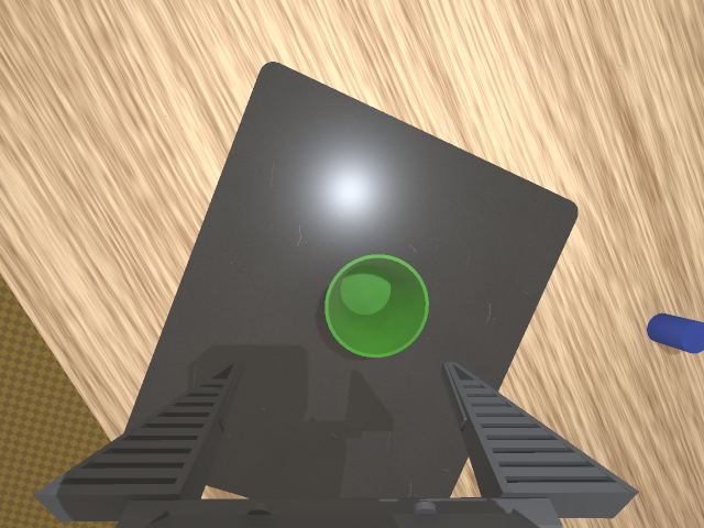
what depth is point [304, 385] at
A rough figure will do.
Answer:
about 34 cm
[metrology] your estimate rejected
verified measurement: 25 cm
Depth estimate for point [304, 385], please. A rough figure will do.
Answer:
25 cm
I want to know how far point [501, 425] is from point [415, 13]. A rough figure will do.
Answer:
about 28 cm
